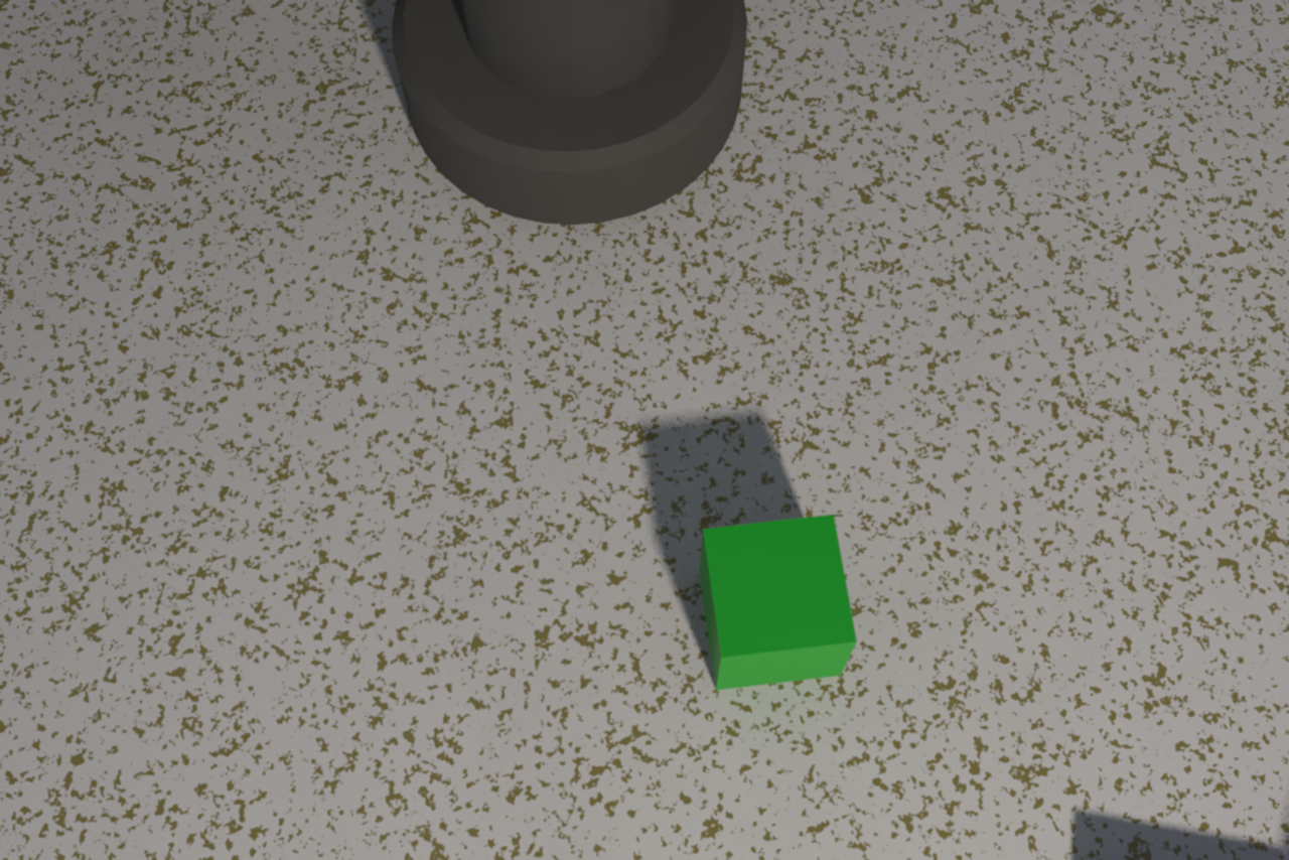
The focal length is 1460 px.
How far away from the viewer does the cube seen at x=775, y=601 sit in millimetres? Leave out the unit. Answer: 347
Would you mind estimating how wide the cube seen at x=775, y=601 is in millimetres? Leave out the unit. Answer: 34
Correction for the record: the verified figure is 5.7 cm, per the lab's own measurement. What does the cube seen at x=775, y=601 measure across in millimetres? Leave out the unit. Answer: 57
